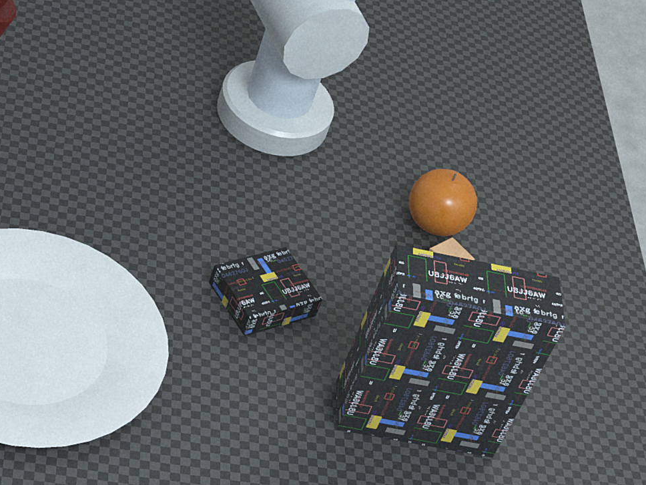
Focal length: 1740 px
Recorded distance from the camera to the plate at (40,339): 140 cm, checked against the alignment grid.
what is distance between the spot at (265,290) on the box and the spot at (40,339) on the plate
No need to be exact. 20 cm
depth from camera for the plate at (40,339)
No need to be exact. 140 cm
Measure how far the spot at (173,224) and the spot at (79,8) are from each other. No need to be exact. 30 cm
